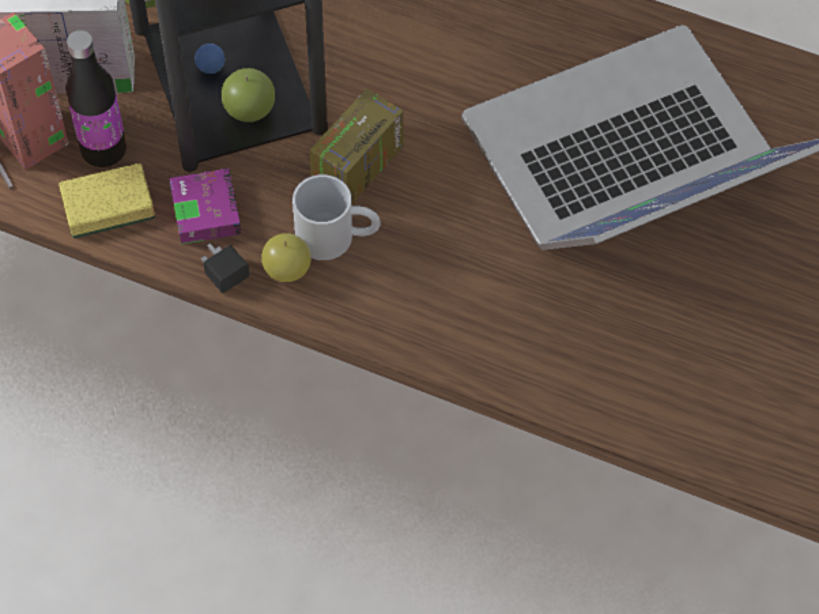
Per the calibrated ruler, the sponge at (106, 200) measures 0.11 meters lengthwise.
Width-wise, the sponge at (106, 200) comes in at 0.08 meters.
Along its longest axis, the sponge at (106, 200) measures 0.11 meters.
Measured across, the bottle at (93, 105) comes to 0.06 meters.
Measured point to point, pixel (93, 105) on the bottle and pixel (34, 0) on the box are 0.16 meters apart.
